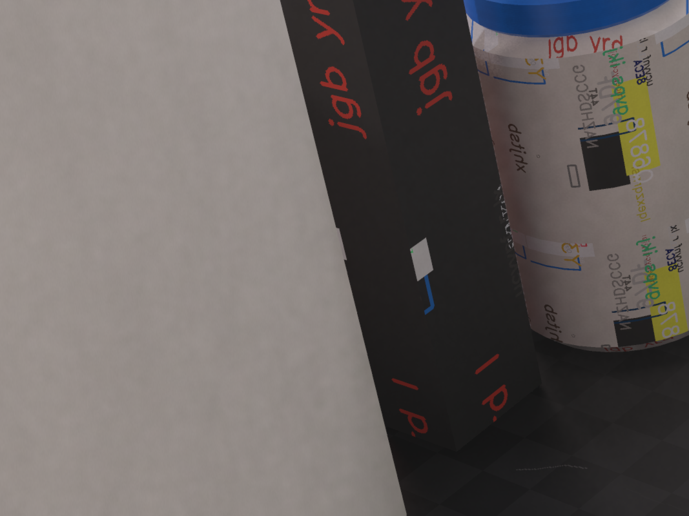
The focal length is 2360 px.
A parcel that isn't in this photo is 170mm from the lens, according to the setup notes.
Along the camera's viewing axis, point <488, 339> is 807mm out.
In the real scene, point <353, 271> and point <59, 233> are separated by 326mm, point to point.
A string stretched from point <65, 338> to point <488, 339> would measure 350mm.
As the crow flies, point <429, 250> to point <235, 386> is 193mm.
